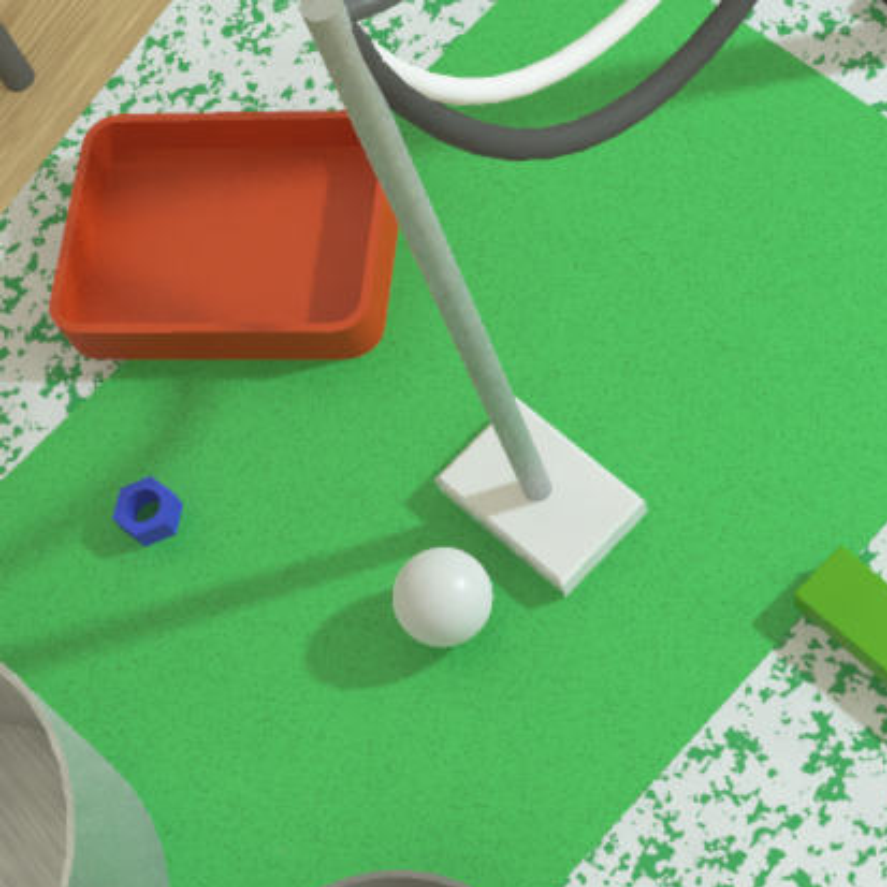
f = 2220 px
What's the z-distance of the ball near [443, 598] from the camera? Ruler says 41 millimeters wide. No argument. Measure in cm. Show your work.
Actual size: about 4.1 cm (your figure)
Endpoints: (394, 597), (490, 597)
Size in pixels = 490 - 394 = 96 px
Depth = focal length * actual size / size in pixels = 2220 * 4.1 / 96 = 94.8 cm
